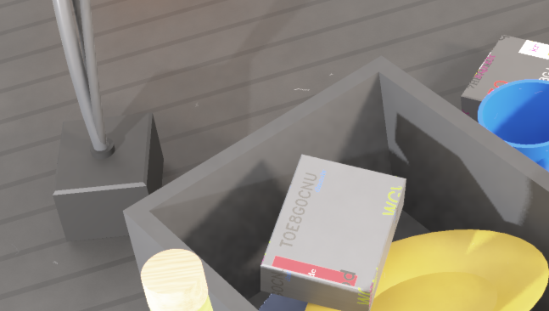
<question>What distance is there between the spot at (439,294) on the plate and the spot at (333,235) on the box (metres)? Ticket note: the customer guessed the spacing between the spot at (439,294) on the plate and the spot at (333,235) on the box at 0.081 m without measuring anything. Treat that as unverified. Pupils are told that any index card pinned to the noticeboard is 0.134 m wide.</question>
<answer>0.071 m</answer>
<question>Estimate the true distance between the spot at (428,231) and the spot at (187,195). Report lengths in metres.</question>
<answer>0.19 m</answer>
